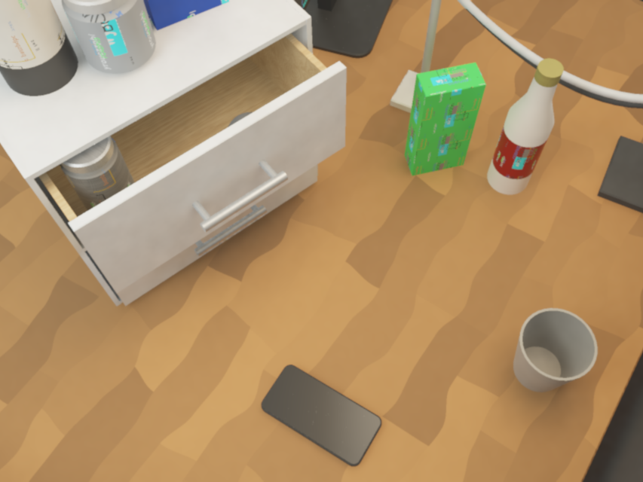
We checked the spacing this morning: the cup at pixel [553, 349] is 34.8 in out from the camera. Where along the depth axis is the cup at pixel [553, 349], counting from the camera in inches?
34.8

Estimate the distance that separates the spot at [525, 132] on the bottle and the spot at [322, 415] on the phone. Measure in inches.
17.8

